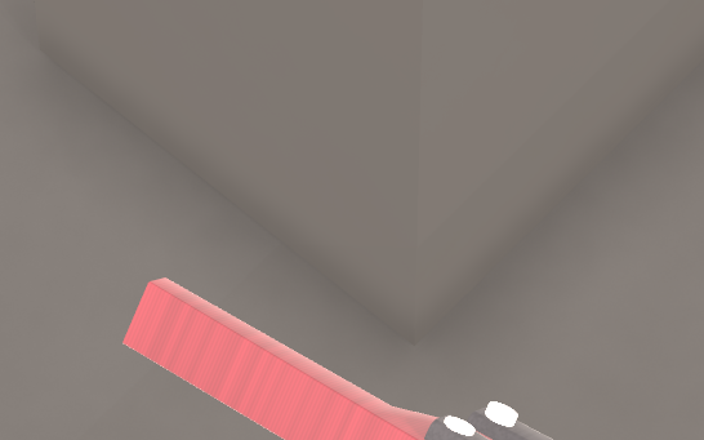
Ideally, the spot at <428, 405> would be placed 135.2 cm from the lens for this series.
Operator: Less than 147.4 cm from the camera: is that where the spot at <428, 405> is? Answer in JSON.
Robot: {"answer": false}
